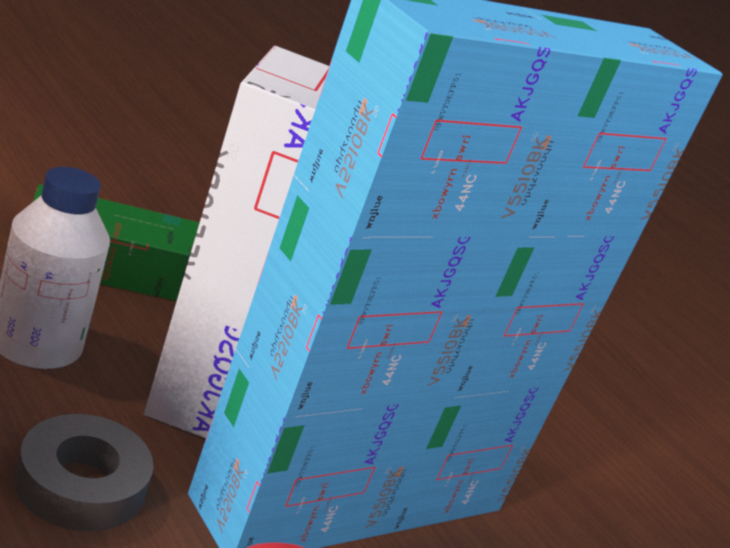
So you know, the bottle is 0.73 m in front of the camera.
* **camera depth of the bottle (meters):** 0.73
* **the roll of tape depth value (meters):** 0.65
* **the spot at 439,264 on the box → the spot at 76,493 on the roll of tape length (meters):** 0.25
